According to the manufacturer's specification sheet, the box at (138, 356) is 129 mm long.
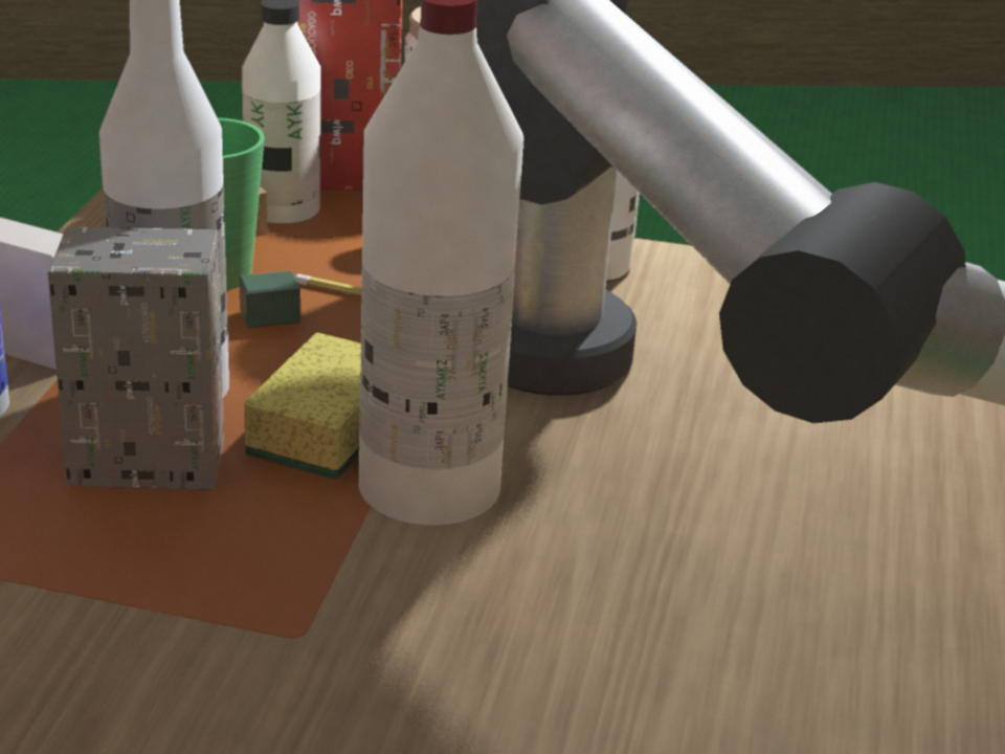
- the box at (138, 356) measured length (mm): 129
